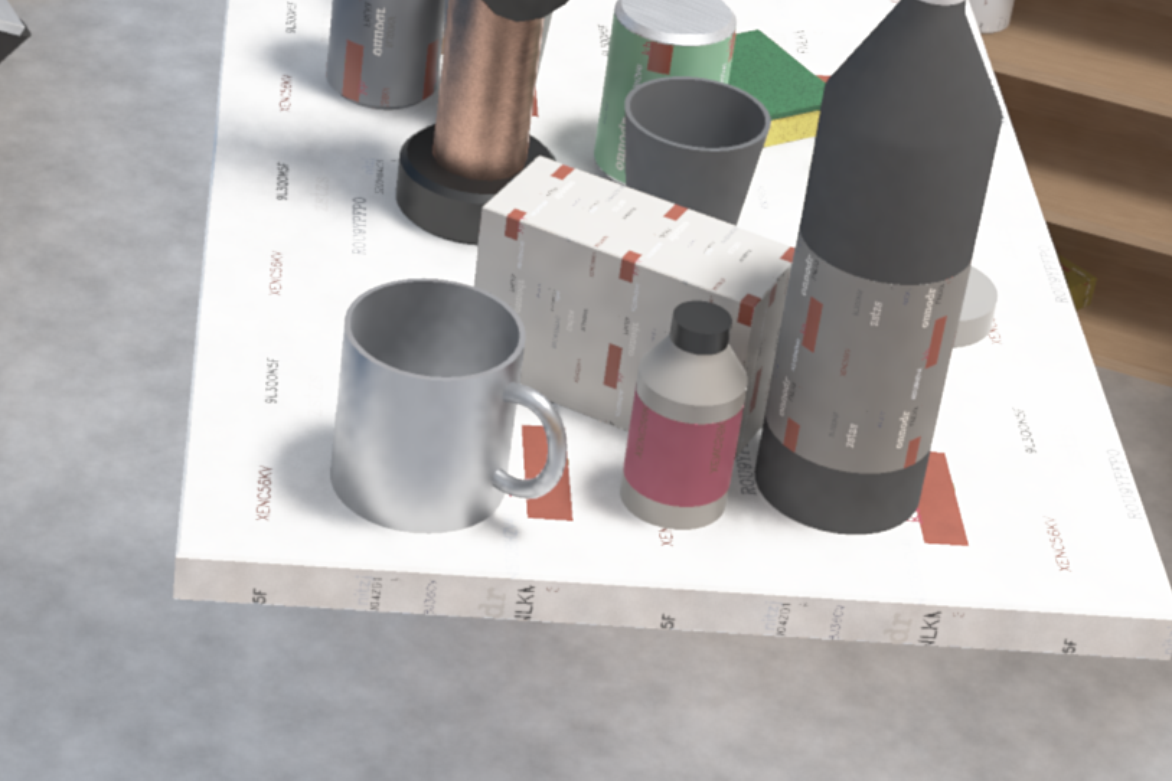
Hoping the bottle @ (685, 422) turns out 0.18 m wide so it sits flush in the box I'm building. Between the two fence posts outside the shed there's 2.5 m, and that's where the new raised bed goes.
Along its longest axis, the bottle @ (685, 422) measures 0.12 m.
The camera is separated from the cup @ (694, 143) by 1.8 m.
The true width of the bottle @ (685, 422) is 0.05 m.
